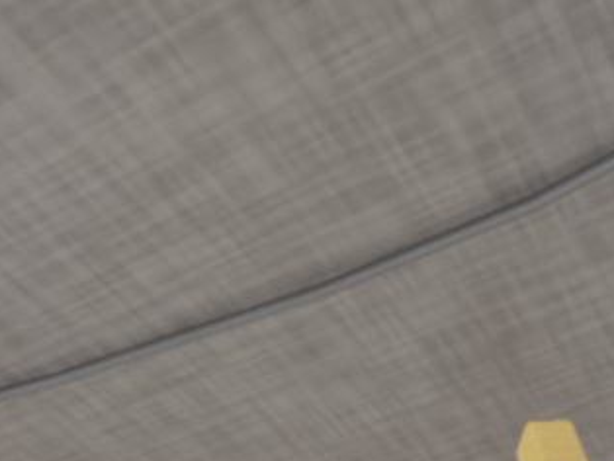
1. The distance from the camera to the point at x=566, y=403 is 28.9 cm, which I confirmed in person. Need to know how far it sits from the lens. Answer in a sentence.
Relative to the camera, the point at x=566, y=403 sits at a depth of 28.9 cm.
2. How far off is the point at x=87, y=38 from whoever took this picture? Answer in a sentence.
The camera depth at the point at x=87, y=38 is 18.3 cm.
